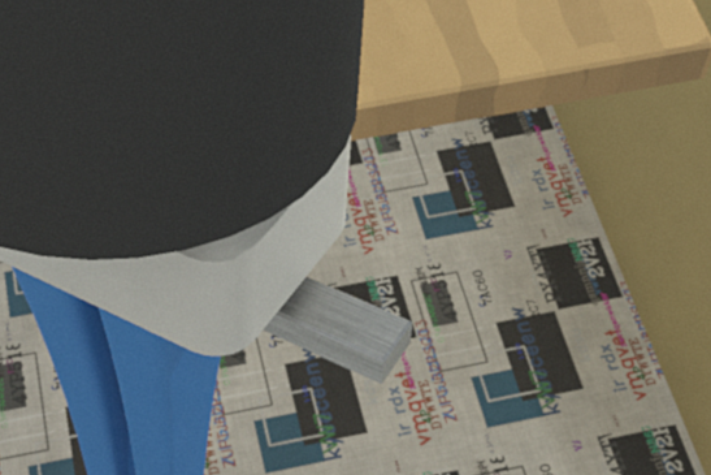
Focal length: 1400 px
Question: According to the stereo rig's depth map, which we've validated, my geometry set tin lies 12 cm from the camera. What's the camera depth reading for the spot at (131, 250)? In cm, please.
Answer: 18.6

